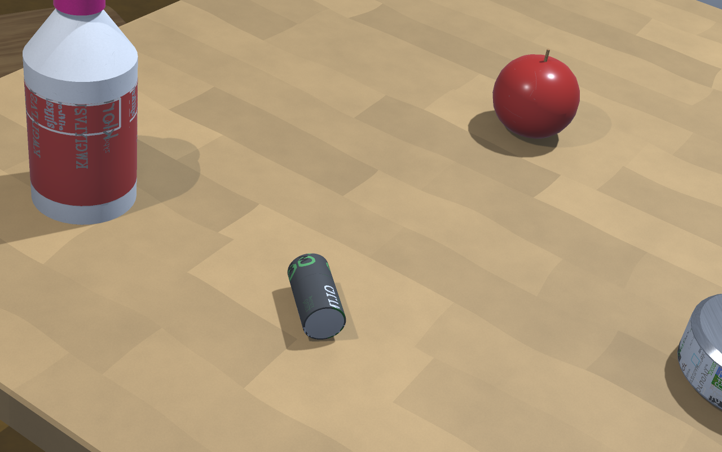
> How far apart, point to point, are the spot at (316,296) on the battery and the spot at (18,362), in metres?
0.169
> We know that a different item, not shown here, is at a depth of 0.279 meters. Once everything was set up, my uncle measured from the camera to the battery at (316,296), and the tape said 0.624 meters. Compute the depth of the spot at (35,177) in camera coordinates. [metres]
0.679
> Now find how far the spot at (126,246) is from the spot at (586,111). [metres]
0.419
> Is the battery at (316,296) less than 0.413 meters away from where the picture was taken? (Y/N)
N
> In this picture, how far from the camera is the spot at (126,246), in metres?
0.677
